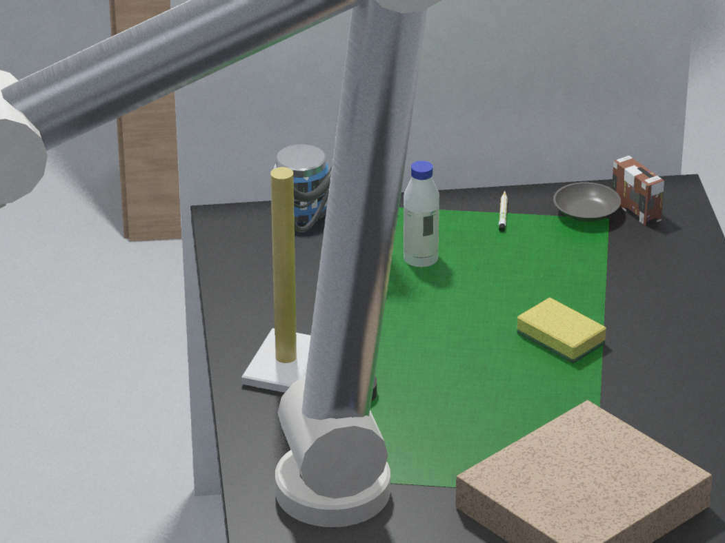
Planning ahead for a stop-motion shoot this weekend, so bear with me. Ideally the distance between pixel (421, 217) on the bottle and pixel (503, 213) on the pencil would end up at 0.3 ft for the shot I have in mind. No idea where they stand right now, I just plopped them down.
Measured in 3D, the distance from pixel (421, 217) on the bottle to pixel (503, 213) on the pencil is 0.6 ft.
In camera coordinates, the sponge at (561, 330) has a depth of 11.4 ft.
